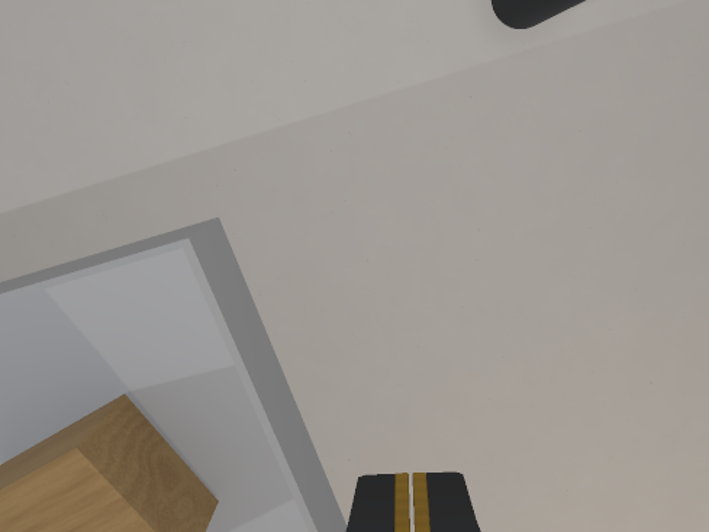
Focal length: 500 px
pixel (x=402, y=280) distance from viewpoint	82.8cm
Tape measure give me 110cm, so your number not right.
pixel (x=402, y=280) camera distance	110cm
